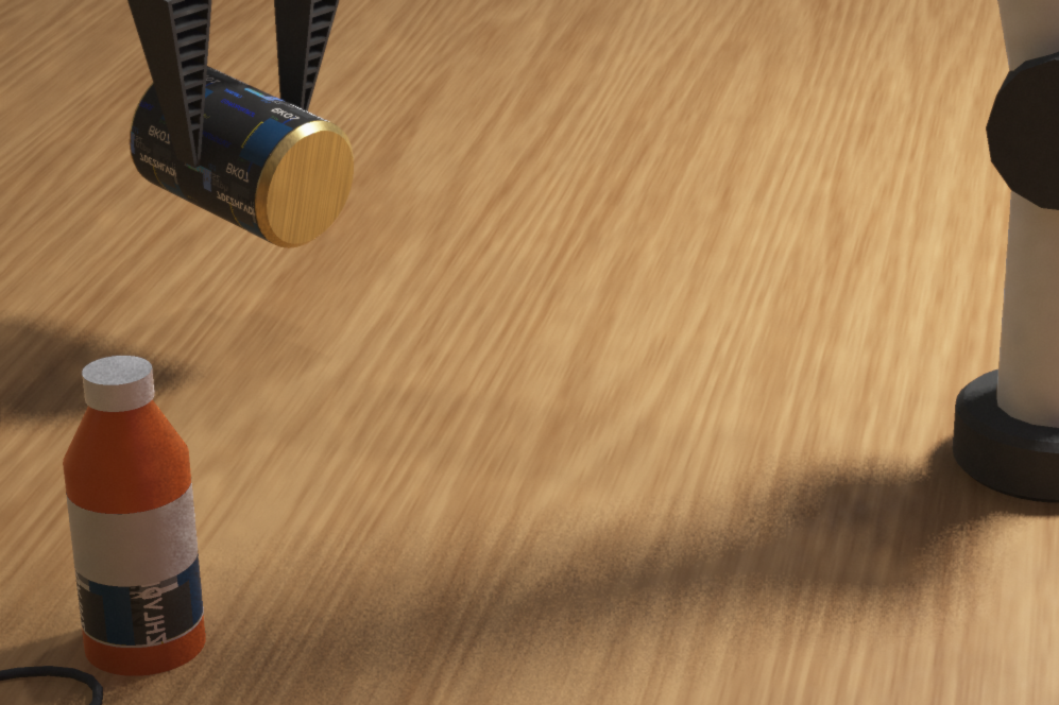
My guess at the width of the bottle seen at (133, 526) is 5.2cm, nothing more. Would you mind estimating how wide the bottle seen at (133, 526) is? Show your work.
Depth: about 107.7 cm
Edge pixels: (69, 521), (193, 509)
Size in pixels = sqrt((193 - 69)^2 + (521 - 509)^2) = 125 px
Focal length: about 2420 px
Actual size = depth * size in pixels / focal length = 107.7 * 125 / 2420 = 5.6 cm
